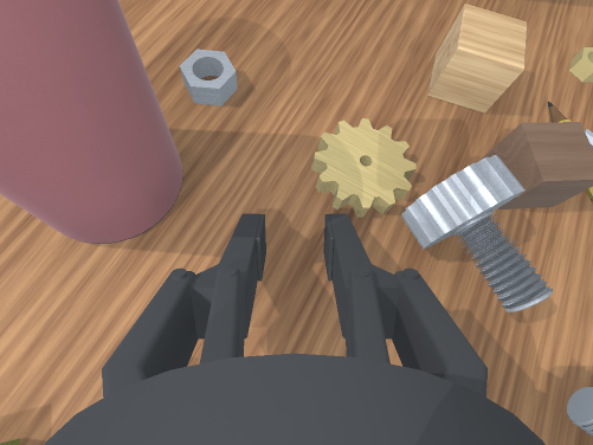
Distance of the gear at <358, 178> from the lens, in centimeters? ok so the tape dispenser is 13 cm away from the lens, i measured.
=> 17
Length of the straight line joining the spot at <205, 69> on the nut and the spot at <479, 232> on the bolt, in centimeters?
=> 16
